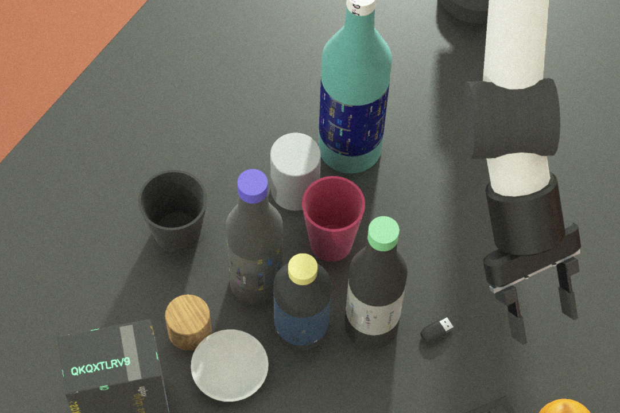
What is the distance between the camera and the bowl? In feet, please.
5.2
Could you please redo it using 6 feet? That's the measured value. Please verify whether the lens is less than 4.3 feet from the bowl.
no
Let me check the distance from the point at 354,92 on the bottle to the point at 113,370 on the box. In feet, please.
1.5
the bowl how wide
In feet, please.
0.3
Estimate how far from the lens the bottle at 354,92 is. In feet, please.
5.9
